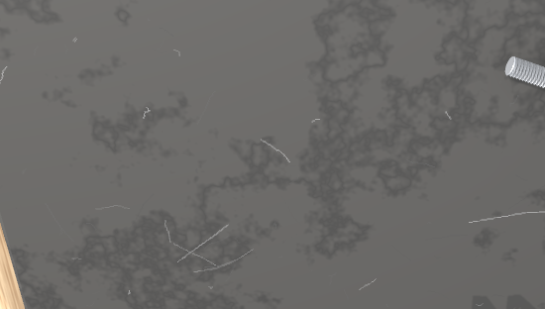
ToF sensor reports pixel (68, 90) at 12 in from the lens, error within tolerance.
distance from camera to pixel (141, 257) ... 13.4 in.
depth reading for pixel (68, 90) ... 12 in.
